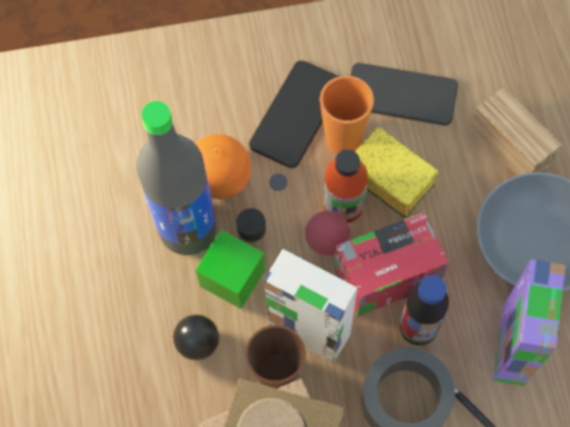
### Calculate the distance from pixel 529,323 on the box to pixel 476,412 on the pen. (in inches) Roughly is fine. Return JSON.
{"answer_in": 7}

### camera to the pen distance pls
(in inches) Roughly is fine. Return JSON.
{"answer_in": 49}

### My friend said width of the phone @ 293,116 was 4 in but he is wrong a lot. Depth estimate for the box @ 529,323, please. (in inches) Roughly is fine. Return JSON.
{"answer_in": 43}

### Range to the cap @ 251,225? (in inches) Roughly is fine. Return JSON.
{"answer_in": 51}

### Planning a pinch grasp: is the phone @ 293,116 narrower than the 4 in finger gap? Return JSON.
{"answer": true}

